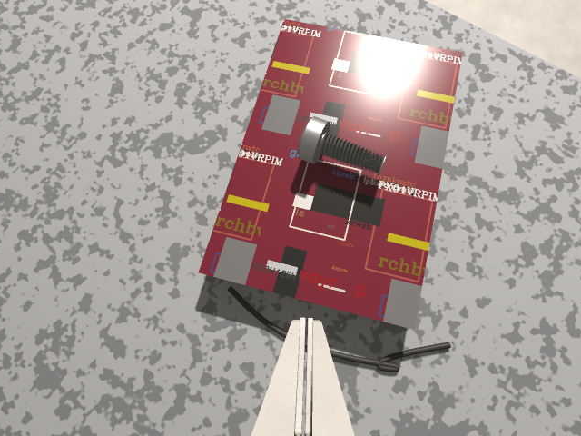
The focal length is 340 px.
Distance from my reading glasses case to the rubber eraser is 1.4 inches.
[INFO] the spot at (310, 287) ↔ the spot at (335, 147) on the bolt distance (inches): 3.7
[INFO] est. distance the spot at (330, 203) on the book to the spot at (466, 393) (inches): 6.2
